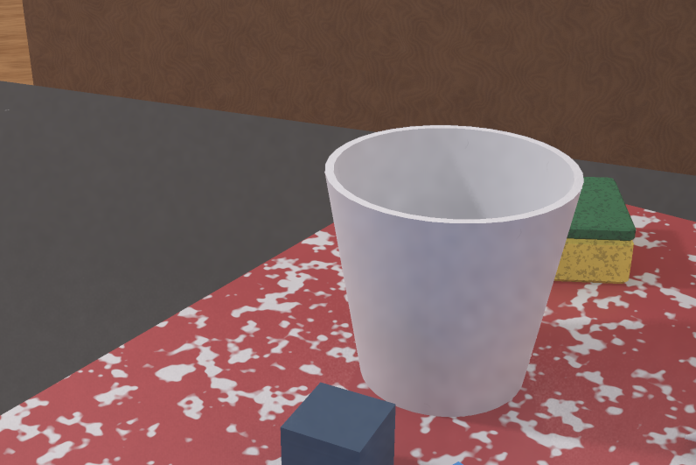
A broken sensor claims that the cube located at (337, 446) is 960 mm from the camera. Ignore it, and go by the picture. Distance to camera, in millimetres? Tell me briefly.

About 291 mm.

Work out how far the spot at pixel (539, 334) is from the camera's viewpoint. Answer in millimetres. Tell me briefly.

397 mm, roughly.

